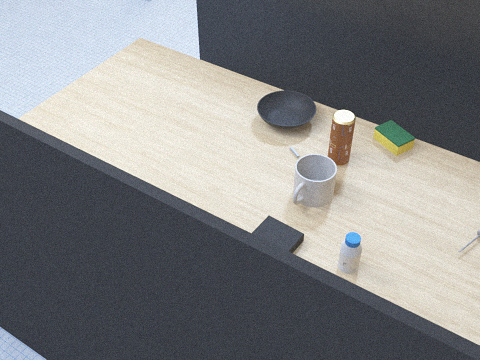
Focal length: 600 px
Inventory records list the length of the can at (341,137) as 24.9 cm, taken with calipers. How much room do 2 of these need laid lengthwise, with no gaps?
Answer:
49.8 cm.
